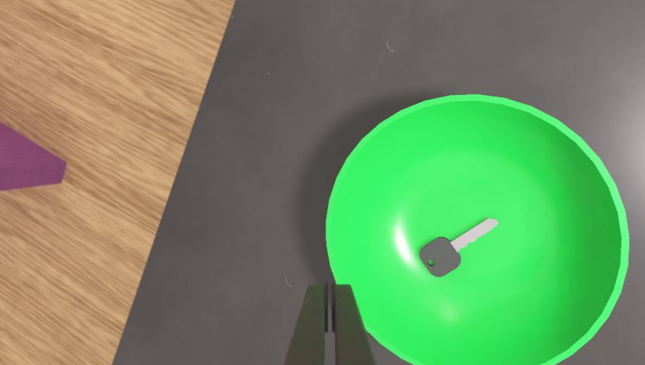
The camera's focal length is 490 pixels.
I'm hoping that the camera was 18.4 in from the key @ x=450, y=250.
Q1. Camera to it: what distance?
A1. 11.3 in

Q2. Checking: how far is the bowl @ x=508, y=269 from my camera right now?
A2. 11 in

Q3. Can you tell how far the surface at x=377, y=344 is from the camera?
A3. 12.5 in

